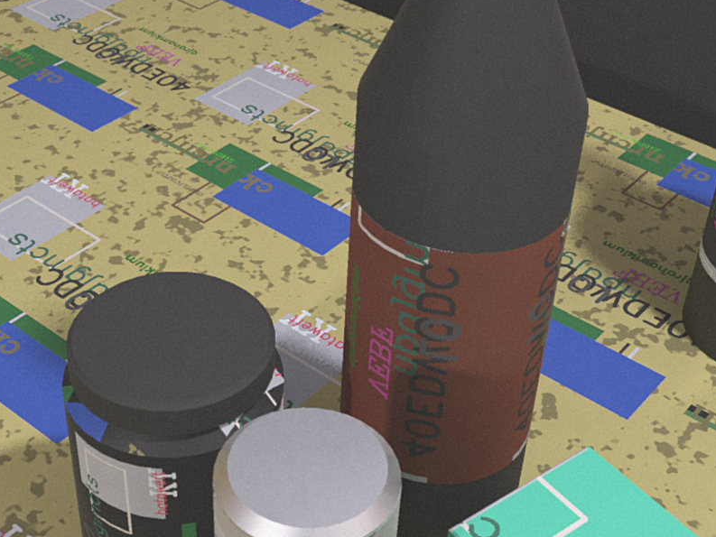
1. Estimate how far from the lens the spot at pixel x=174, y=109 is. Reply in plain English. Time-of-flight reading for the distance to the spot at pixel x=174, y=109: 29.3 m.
About 29.3 inches, going by the photo. Is 29.3 m a typo?
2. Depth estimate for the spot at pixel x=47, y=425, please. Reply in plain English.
Estimated at 21 inches.
